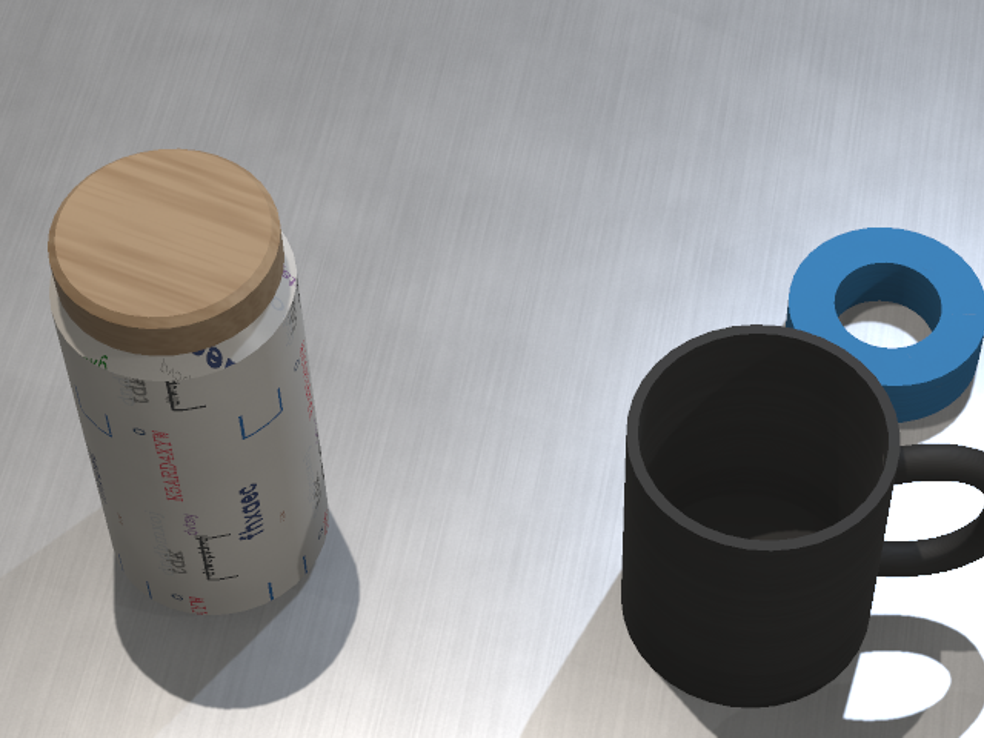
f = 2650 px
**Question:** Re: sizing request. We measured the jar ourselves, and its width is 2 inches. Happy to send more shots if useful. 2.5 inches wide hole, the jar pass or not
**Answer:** yep

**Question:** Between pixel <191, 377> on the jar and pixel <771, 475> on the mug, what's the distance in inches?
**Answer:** ~6.2 inches

